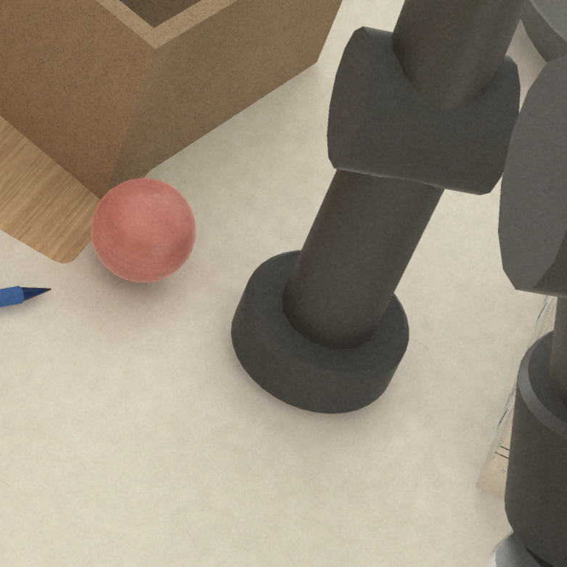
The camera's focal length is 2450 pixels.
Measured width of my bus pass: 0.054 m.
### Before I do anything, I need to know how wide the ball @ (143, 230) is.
0.06 m or so.

